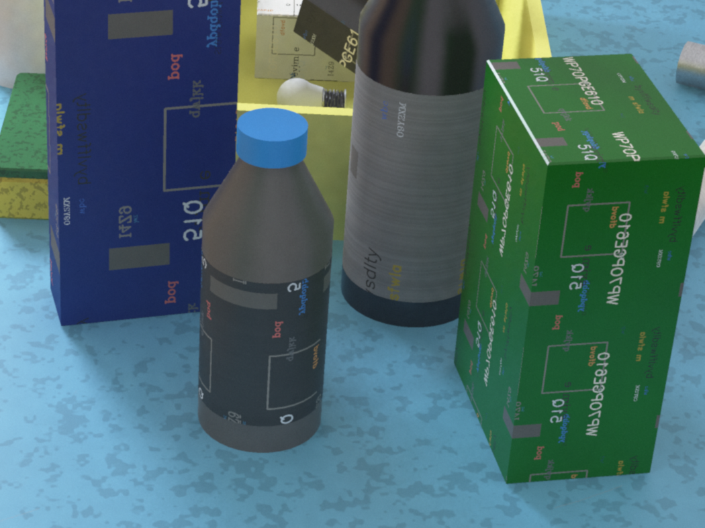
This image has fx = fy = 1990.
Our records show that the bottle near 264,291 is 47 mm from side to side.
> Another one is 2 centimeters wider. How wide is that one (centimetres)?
6.7
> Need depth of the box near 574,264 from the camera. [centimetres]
68.8
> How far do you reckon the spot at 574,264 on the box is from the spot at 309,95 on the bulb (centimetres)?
29.6
